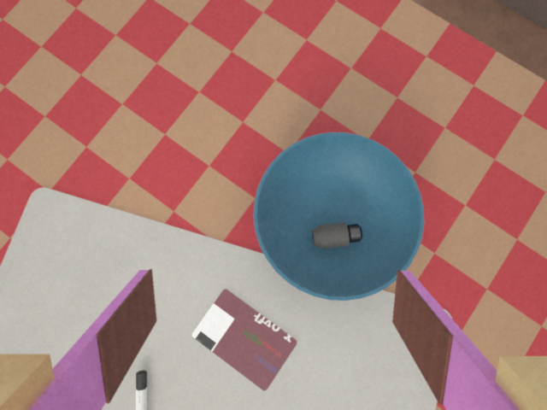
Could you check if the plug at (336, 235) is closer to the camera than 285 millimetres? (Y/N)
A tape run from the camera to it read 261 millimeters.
Y.

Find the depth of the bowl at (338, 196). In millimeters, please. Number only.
285

